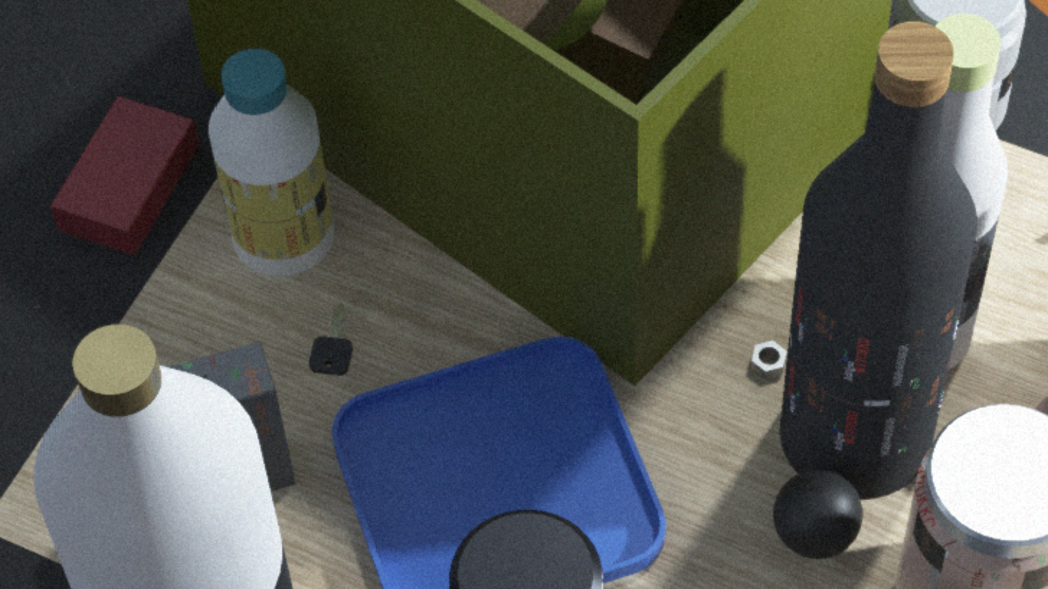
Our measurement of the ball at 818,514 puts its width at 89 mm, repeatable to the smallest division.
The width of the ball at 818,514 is 89 mm.
